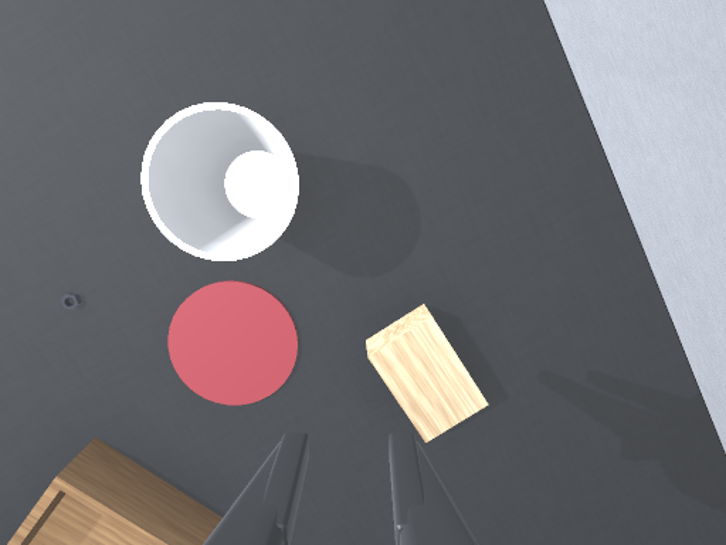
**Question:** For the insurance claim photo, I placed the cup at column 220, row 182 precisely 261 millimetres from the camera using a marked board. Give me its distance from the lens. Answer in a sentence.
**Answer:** The depth is 261 millimetres.

